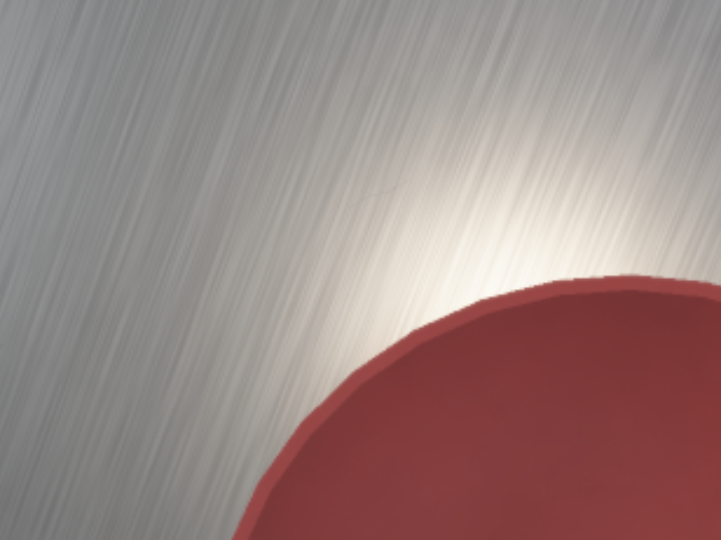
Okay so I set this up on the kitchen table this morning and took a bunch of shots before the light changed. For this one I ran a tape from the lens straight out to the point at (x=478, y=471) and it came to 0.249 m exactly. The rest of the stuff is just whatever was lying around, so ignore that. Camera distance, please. 0.249 m
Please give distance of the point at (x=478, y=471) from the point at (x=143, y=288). 0.09 m
